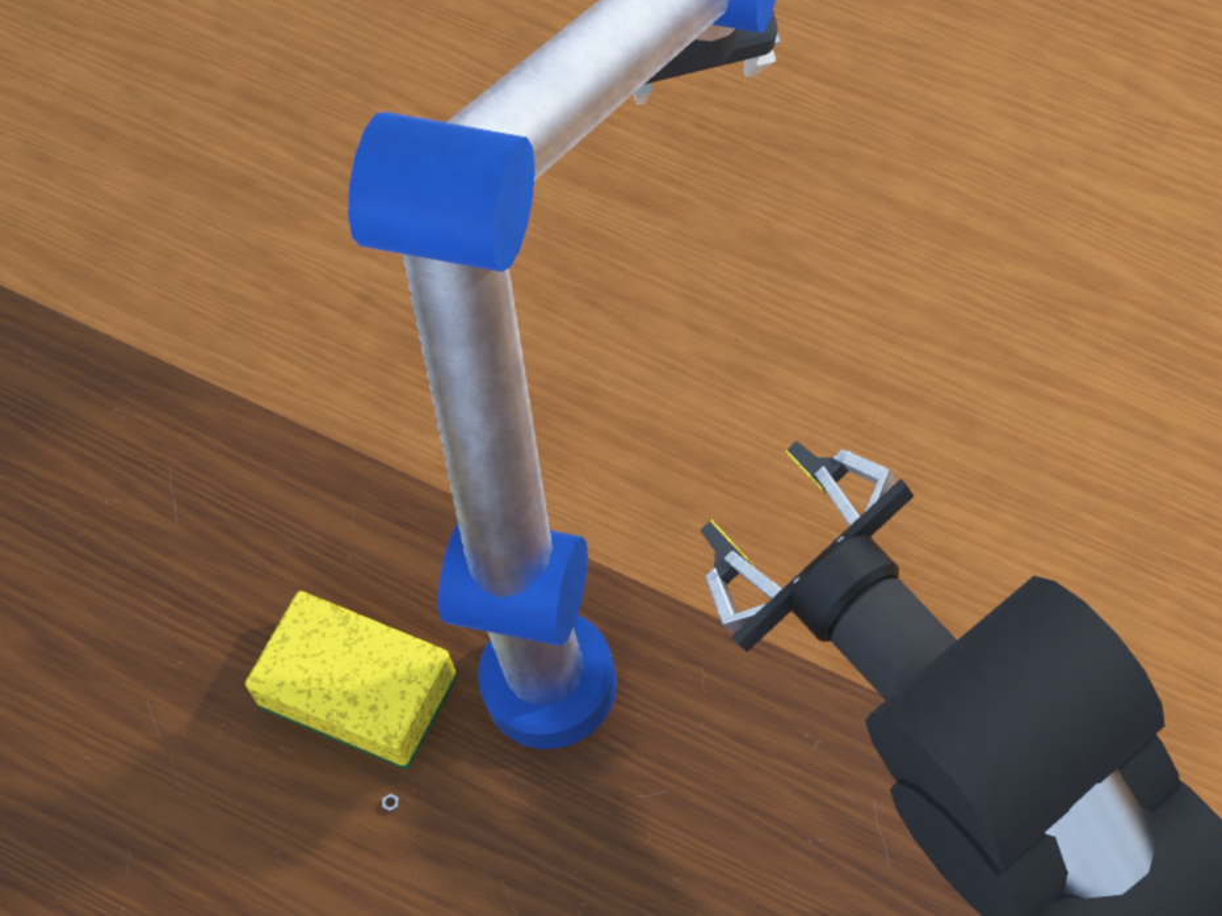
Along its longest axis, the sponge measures 0.12 metres.
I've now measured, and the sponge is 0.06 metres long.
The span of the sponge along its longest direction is 0.06 metres.
